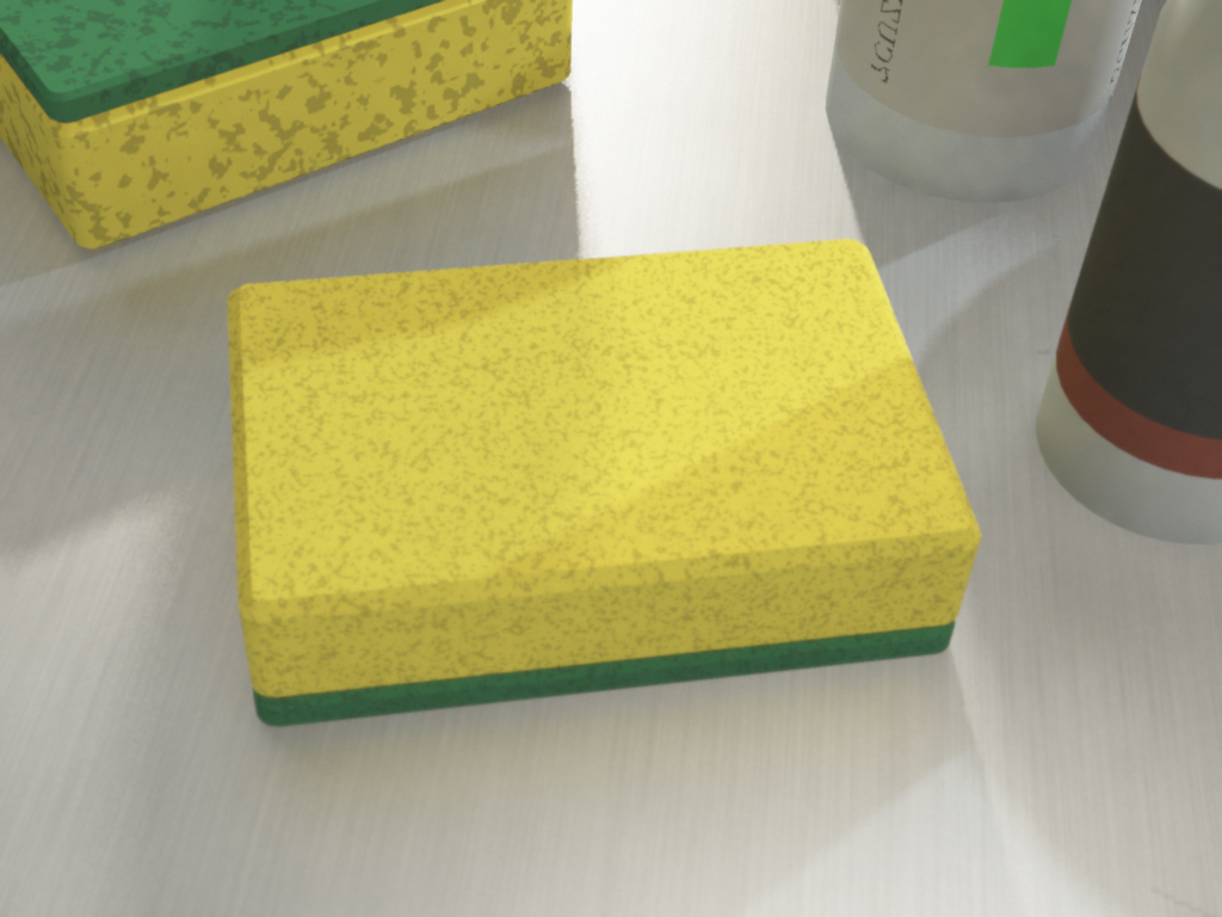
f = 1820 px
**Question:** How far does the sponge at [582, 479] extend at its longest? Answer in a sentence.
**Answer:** That's around 0.098 m.

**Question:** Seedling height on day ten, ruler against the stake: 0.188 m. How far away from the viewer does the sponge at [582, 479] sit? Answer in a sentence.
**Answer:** I'd estimate 0.249 m.

